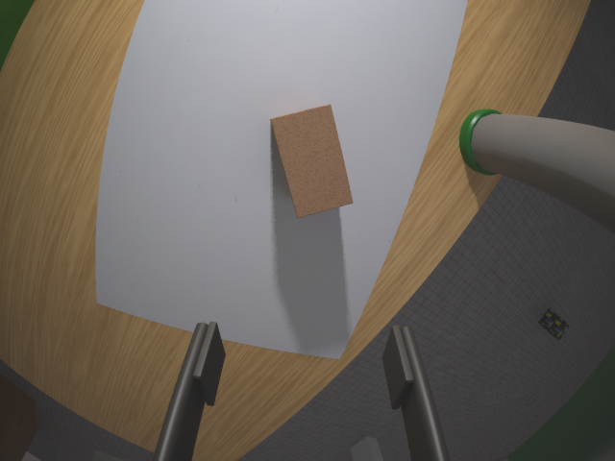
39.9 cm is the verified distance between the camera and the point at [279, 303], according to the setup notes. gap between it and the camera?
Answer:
39.9 cm
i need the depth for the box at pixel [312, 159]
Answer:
26.7 cm
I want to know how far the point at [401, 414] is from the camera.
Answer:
177.7 cm
